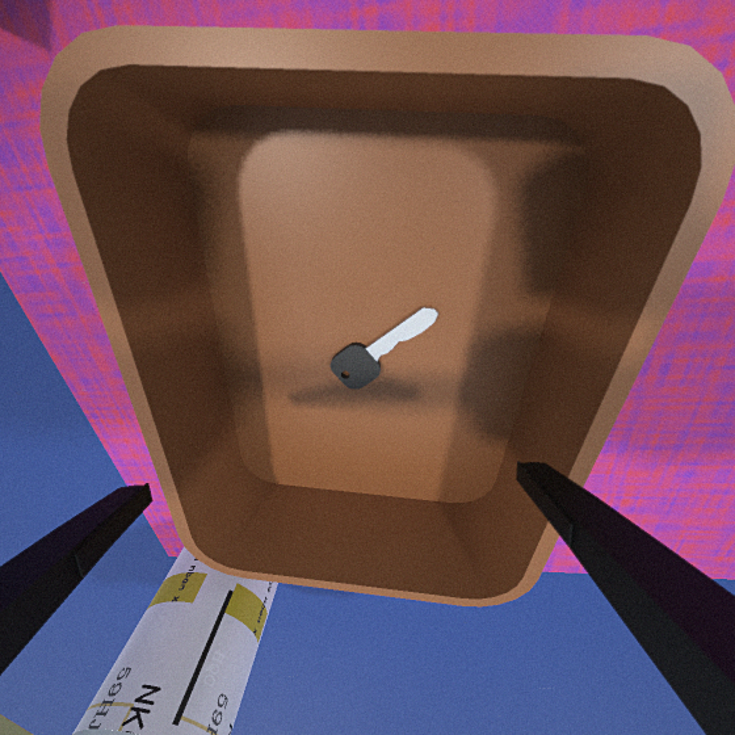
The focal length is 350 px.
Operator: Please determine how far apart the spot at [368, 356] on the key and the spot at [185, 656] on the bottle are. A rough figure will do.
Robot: 15 centimeters
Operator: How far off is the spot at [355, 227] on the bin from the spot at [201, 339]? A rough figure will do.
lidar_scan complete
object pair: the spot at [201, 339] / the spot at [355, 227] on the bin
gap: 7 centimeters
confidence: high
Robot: 7 centimeters
